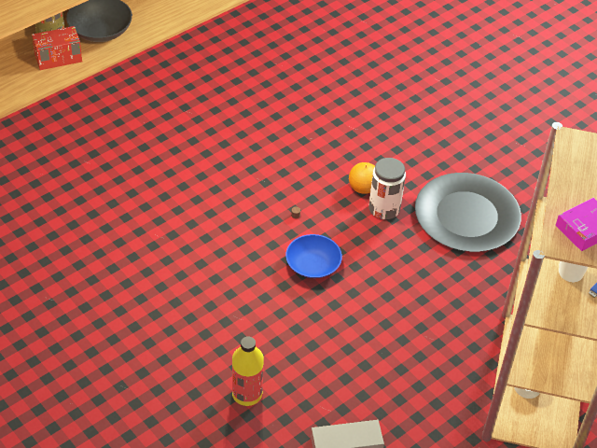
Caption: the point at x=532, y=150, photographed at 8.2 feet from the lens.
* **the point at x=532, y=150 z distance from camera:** 8.2 feet
